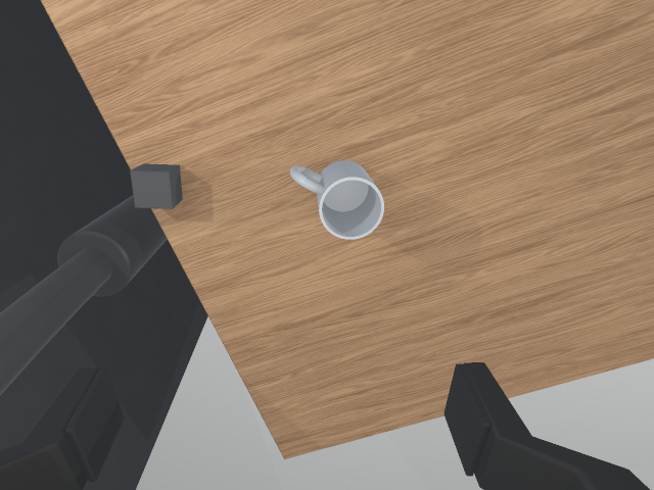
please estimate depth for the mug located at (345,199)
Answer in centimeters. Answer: About 48.8 centimeters.
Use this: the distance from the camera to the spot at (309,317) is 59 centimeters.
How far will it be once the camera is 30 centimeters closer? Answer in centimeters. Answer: 29 centimeters.
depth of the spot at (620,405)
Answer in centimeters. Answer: About 168.8 centimeters.
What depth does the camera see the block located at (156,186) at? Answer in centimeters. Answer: About 46.1 centimeters.
